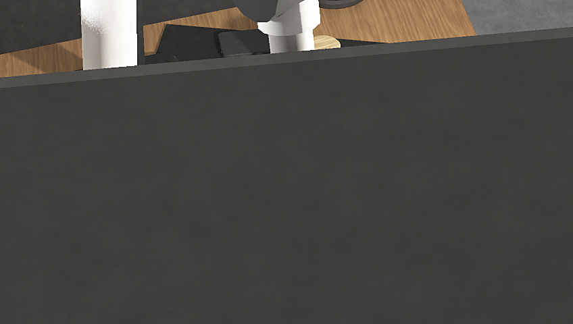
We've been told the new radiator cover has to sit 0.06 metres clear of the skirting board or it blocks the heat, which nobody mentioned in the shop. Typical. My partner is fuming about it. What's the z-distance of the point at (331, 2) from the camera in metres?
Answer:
about 3.03 m
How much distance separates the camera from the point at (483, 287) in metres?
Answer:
about 2.14 m
